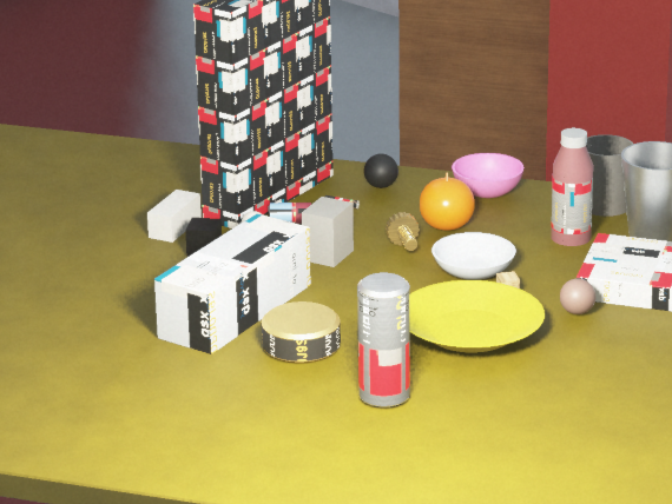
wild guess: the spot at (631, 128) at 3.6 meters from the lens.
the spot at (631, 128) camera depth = 4.6 meters
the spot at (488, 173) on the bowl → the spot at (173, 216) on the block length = 0.4 meters
